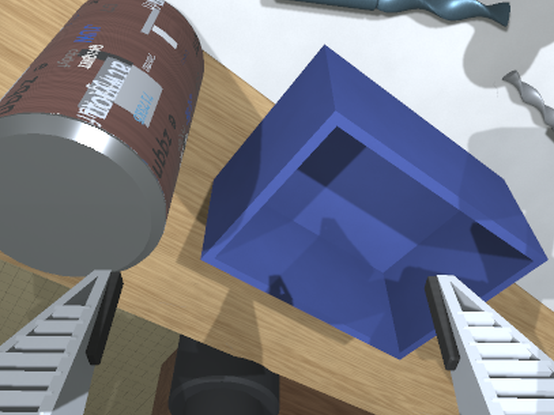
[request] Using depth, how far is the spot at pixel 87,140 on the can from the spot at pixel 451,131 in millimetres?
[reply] 203 millimeters
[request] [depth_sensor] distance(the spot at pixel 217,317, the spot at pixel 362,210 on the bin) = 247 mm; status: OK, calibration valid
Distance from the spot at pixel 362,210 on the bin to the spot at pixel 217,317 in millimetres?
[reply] 247 millimeters
